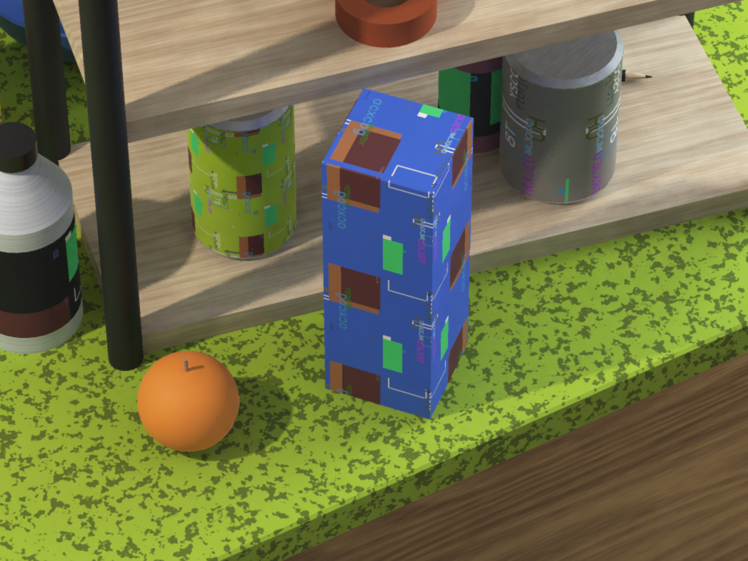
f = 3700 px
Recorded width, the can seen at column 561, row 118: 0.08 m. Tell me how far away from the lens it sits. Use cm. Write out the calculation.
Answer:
Actual size = 8.0 cm (as stated)
Edges: (501, 114), (618, 117)
Apparent size = √((618 − 501)² + (117 − 114)²) = 117 px
Depth = focal length × actual size ÷ apparent size = 3700 × 8.0 ÷ 117 = 253.0 cm
